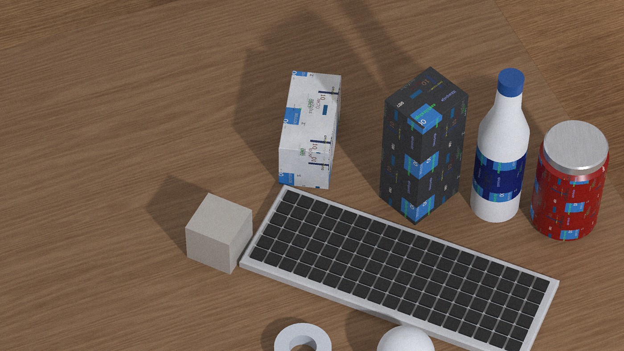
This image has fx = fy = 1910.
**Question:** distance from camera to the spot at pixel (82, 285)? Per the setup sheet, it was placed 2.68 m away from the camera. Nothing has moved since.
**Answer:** 2.68 m.

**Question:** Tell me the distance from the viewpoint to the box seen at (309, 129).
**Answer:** 2.75 m.

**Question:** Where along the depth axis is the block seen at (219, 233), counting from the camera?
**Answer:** 2.65 m.

